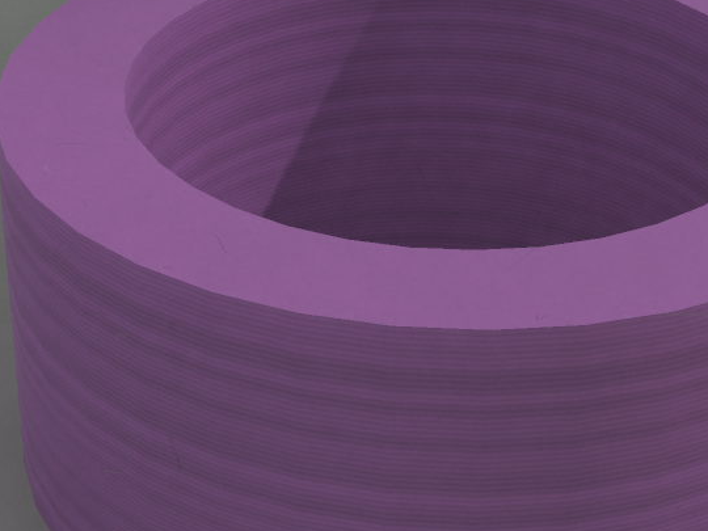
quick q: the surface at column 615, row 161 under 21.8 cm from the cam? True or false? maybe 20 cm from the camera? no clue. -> False
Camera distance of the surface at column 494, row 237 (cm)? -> 29.8
